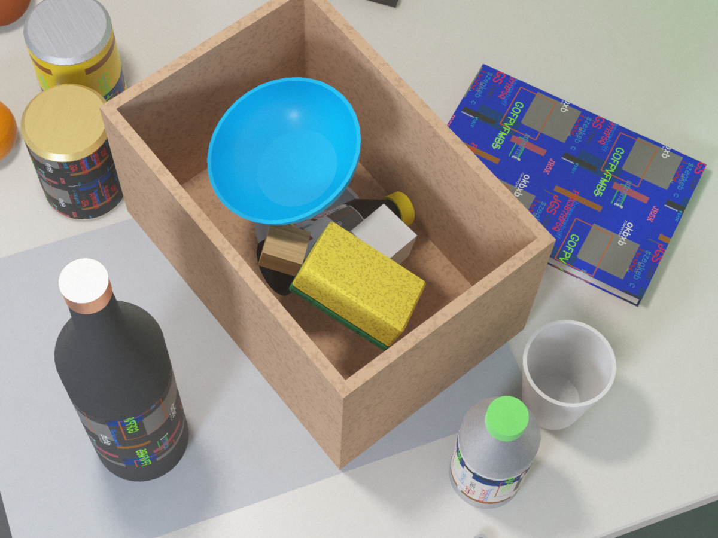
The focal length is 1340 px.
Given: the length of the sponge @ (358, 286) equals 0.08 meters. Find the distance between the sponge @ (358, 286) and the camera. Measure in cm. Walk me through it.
Physical span ≈ 8.0 cm (your figure)
Edges: (308, 254), (409, 319)
Span in pixels = √((409 - 308)² + (319 - 254)²) = 120 px
Distance from the camera = focal length · physical span / span in pixels = 1340 · 8.0 / 120 = 89.3 cm
